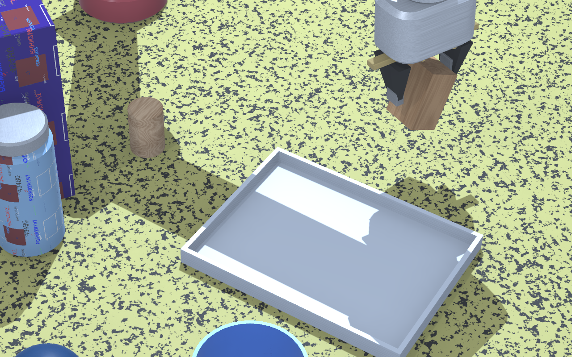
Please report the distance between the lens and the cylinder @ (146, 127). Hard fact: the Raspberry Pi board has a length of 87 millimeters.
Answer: Around 1163 millimeters.
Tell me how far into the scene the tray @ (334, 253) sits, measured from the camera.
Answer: Around 1099 millimeters.
